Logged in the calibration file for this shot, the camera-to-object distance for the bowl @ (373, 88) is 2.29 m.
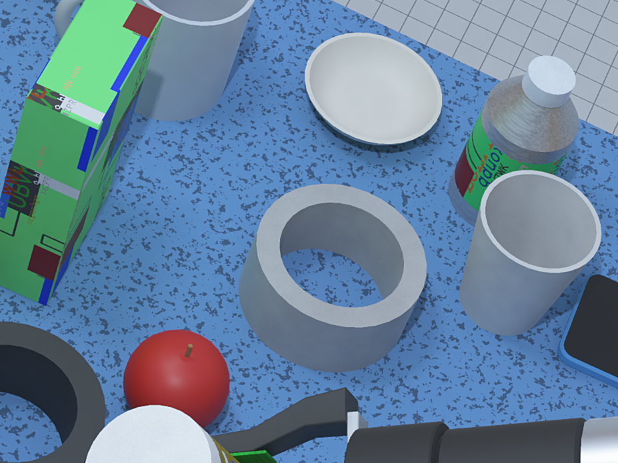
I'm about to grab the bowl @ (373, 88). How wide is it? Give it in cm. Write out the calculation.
Distance ≈ 229.0 cm (as stated)
Opposite edges: (310, 58), (436, 121)
Apparent span = √((436 - 310)² + (121 - 58)²) = 141 px
Focal length ≈ 2750 px
Actual span = distance × apparent span / focal length = 229.0 × 141 / 2750 = 11.7 cm
